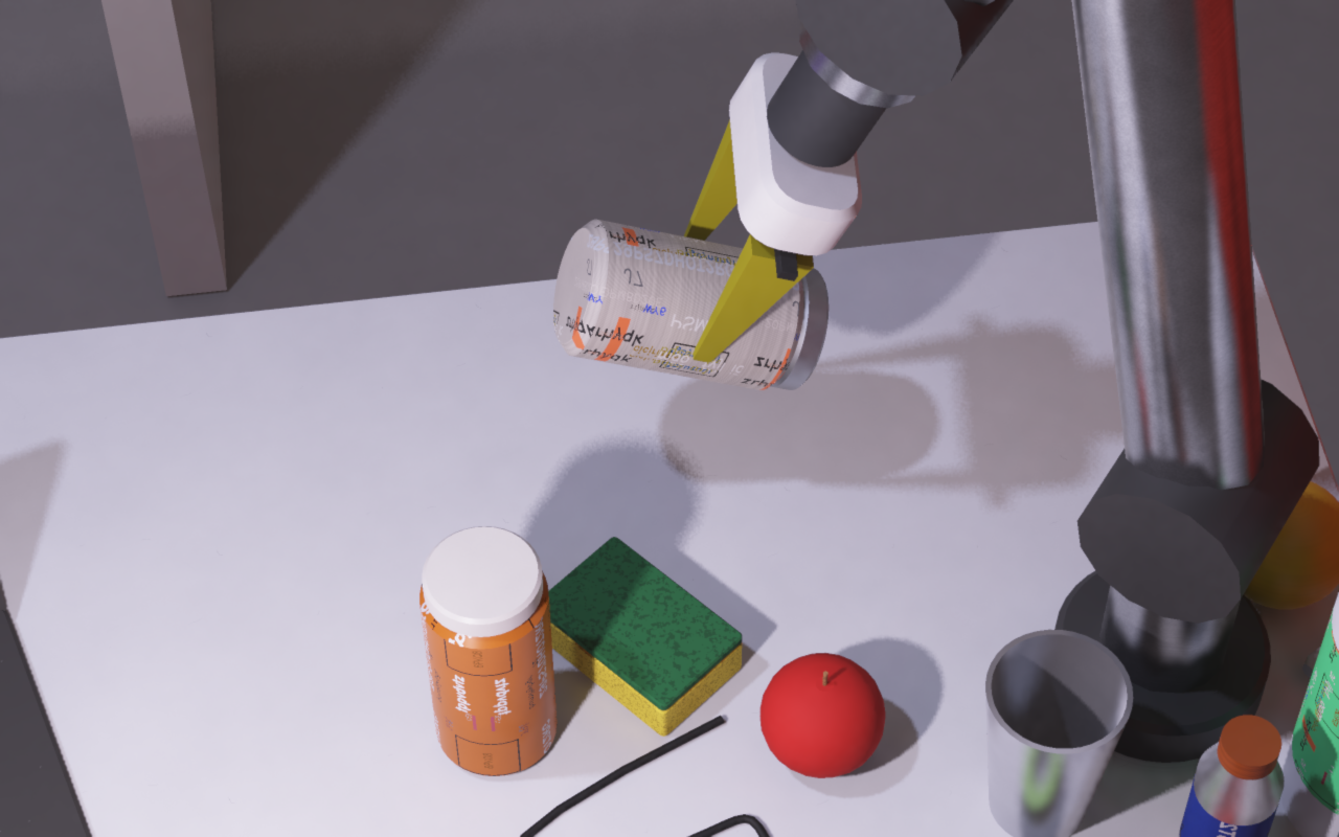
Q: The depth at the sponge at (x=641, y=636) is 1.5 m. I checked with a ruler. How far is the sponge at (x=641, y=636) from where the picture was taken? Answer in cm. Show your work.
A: Depth = 150.0 cm (from the question)
No estimate is needed, so the answer is 150.0 cm.
